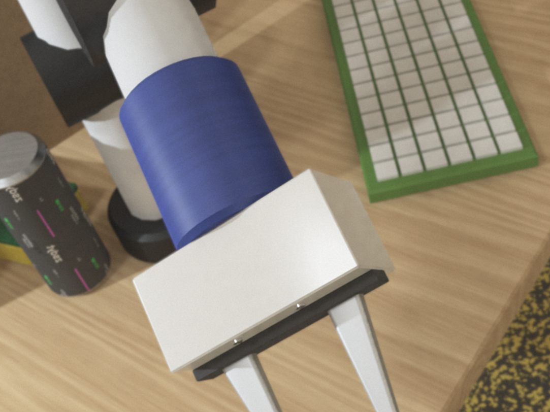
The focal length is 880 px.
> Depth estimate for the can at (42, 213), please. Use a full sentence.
The distance from the camera to the can at (42, 213) is 61.1cm.
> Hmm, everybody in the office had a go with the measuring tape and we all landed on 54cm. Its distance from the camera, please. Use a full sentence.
The depth of the can at (42, 213) is 54cm.
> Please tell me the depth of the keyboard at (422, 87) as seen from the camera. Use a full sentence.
The keyboard at (422, 87) sits 64.6cm from the camera.
